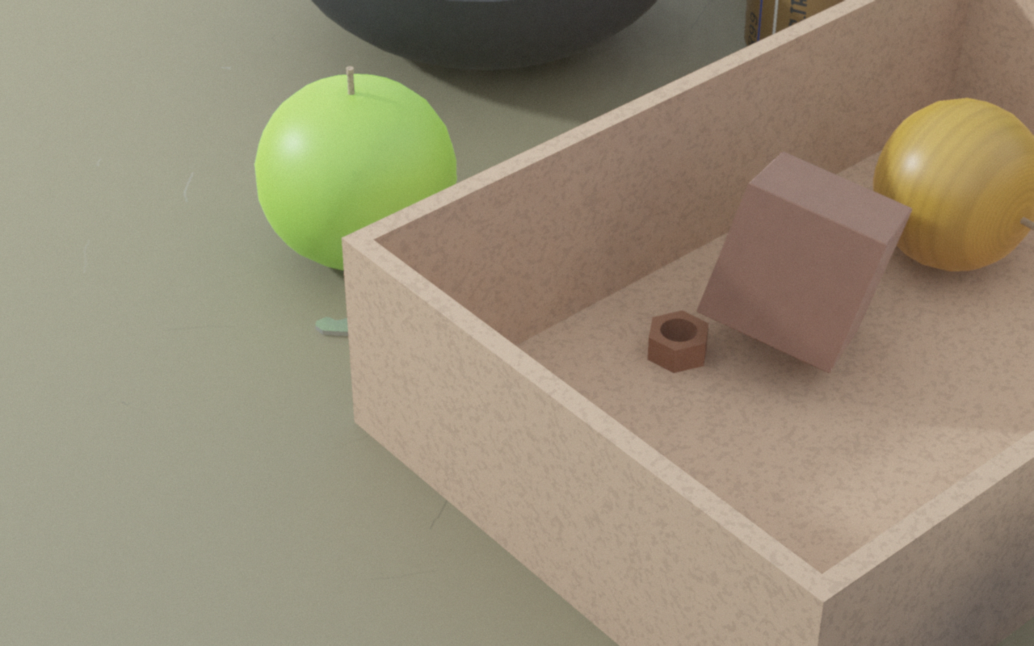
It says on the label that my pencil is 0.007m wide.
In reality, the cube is 0.05m wide.
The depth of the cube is 0.637m.
